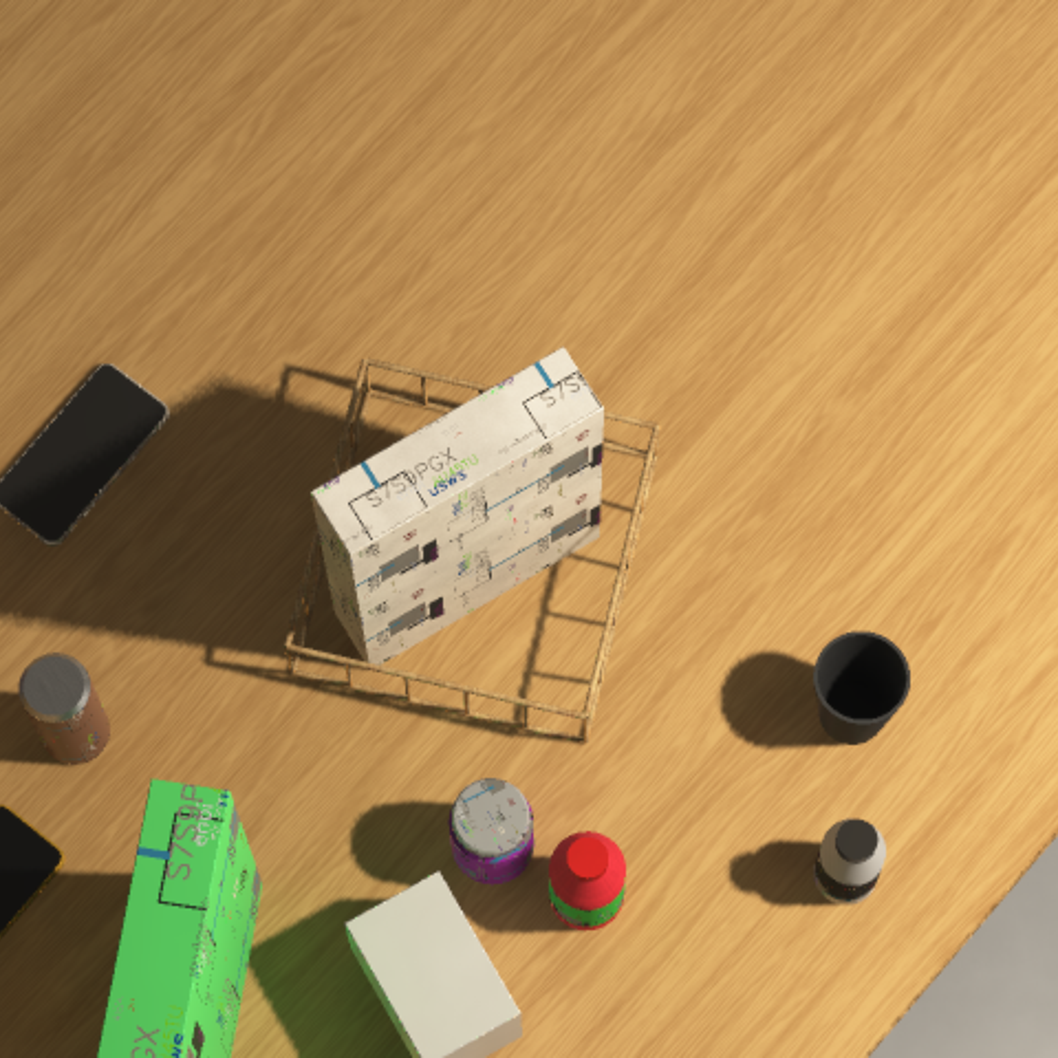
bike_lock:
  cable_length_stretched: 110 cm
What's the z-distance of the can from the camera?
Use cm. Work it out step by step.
Actual size ≈ 5.1 cm
Endpoints: (33, 724), (96, 693)
Size in pixels = sqrt((96 - 33)^2 + (724 - 693)^2) = 70 px
Focal length ≈ 3720 px
Depth = focal length * actual size / size in pixels = 3720 * 5.1 / 70 = 271.0 cm
